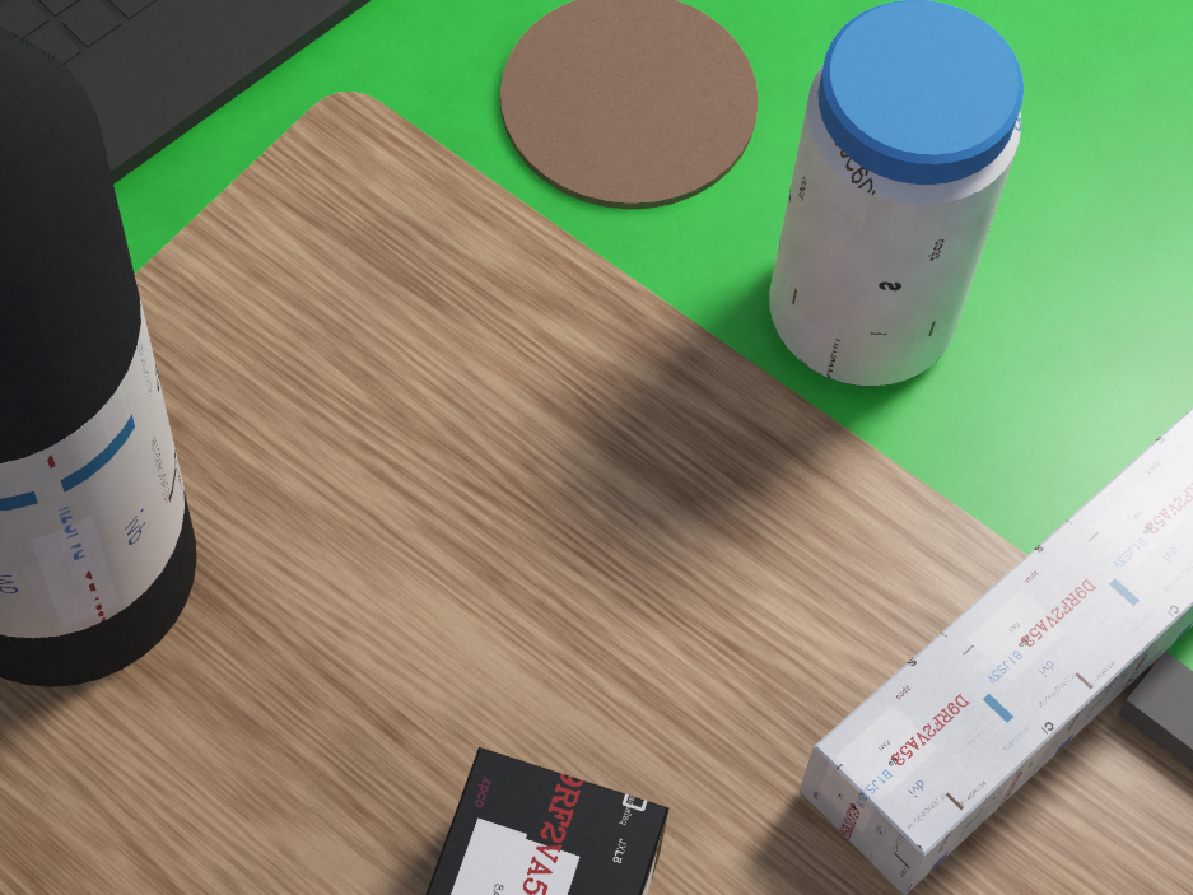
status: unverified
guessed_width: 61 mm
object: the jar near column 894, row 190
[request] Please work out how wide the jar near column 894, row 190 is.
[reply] 63 mm
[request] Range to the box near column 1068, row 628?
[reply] 768 mm
